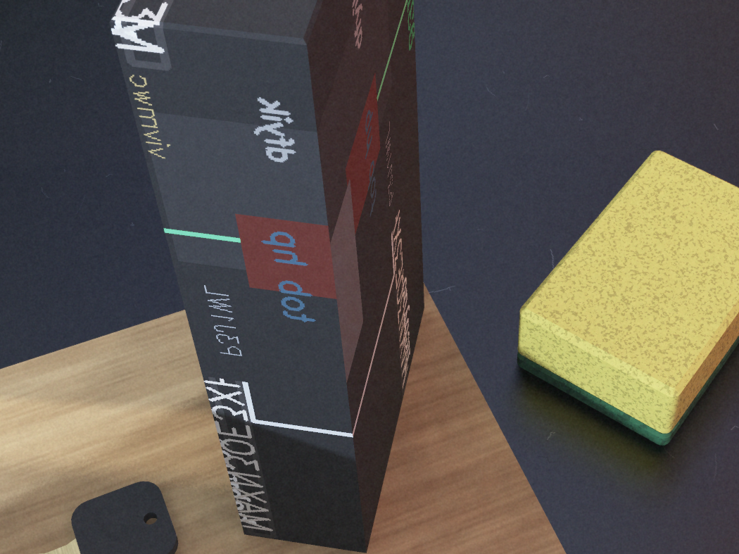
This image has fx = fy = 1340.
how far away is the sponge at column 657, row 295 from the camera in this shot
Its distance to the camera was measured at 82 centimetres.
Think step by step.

Depth ~ 82.0 cm (from the question)
Answer: 82.0 cm
